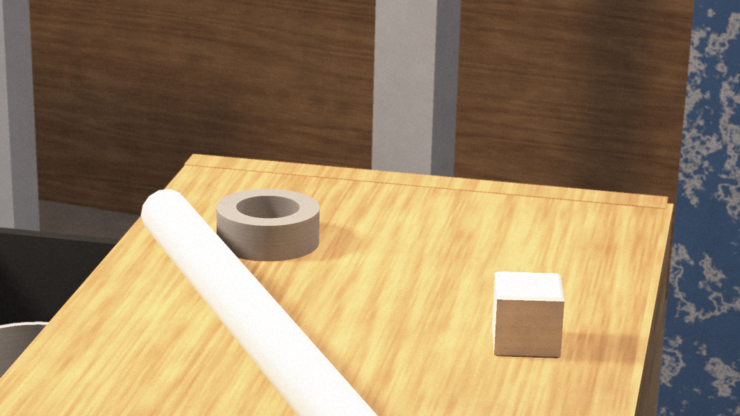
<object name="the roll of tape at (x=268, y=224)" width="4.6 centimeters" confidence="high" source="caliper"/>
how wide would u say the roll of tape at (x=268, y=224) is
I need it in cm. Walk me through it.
True span = 4.6 cm (from the question)
There's nothing to calculate: the width is 4.6 cm.
